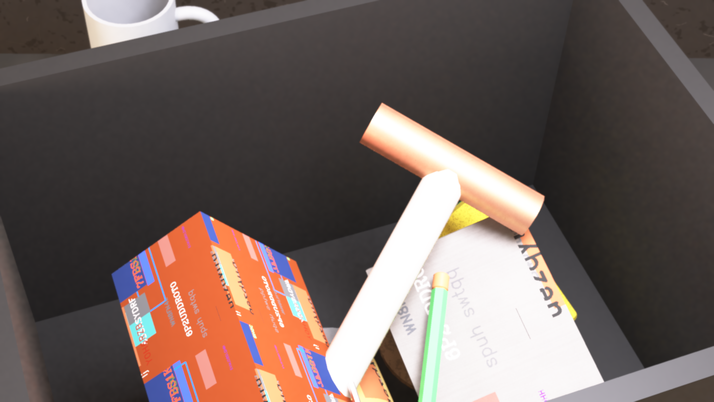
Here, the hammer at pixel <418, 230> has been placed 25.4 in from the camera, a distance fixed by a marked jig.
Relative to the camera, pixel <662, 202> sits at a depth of 26.7 in.
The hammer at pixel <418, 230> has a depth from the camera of 25.4 in.
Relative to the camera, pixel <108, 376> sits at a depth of 29.2 in.
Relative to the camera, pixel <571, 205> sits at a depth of 31.4 in.
